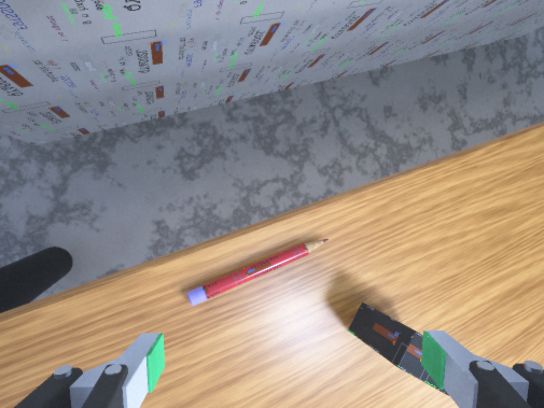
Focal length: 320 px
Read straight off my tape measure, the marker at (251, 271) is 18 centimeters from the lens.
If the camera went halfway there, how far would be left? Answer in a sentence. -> It works out to 9 centimeters.
